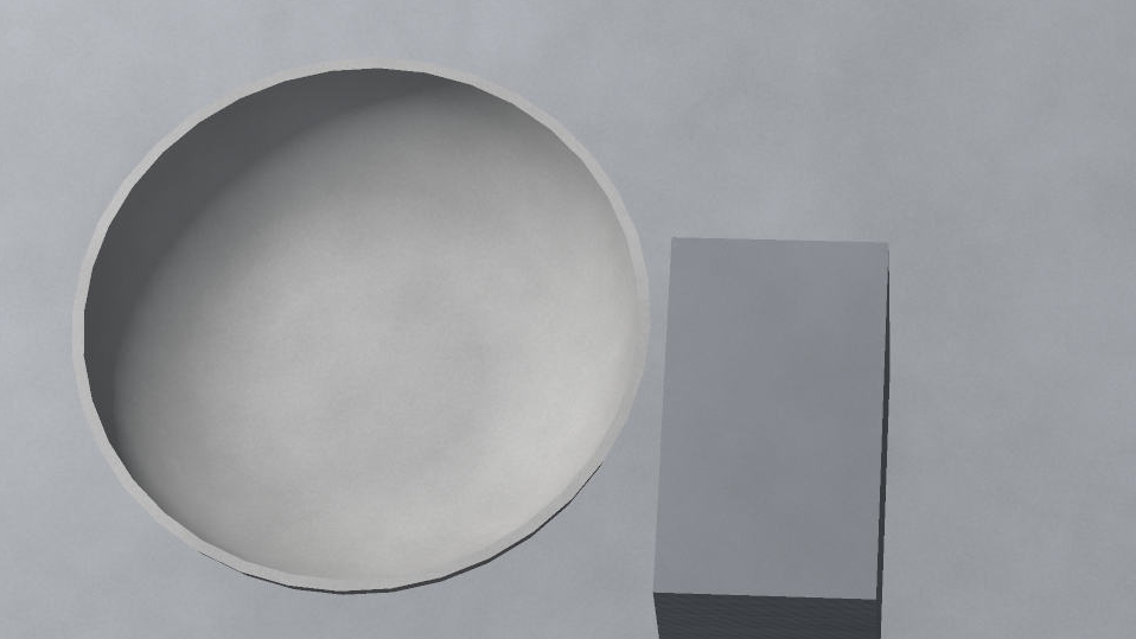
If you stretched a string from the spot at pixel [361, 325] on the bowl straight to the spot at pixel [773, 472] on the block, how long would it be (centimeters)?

15

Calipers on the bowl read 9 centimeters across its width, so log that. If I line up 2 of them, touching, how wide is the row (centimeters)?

18

